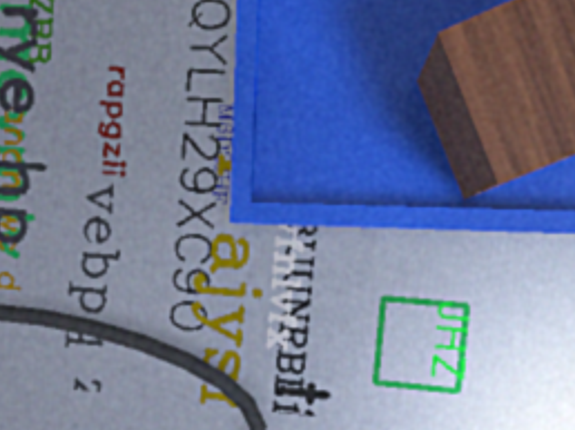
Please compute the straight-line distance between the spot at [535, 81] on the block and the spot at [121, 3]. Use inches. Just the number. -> 6.1
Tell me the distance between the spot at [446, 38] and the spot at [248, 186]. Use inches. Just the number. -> 3.3
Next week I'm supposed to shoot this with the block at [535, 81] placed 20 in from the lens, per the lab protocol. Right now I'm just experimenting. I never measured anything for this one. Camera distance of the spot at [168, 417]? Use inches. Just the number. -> 8.9
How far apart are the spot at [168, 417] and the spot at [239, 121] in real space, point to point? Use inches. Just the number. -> 4.6
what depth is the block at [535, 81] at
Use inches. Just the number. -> 6.9
